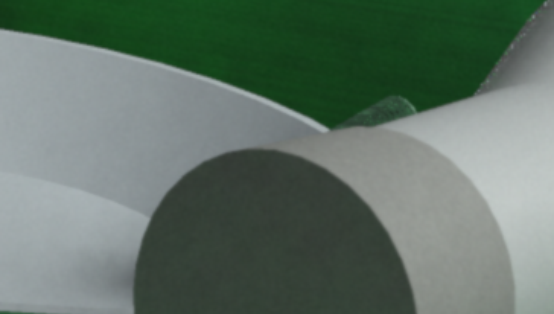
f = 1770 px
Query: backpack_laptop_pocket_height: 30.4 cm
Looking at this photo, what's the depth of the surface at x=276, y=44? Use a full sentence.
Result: Relative to the camera, the surface at x=276, y=44 sits at a depth of 46.5 cm.
